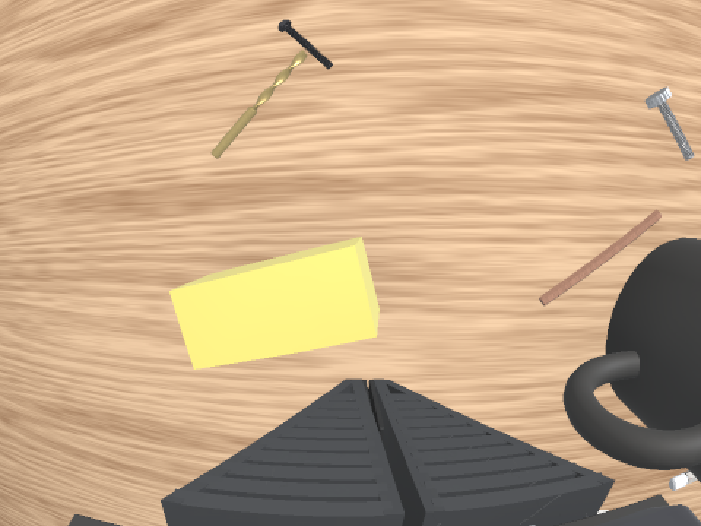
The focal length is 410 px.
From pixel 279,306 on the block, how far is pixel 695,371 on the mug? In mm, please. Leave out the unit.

124

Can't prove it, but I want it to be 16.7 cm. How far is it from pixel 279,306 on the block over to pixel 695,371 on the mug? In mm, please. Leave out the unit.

124

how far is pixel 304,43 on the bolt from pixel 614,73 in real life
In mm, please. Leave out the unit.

119

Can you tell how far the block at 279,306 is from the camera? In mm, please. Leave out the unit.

119

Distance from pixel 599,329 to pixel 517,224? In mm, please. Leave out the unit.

55

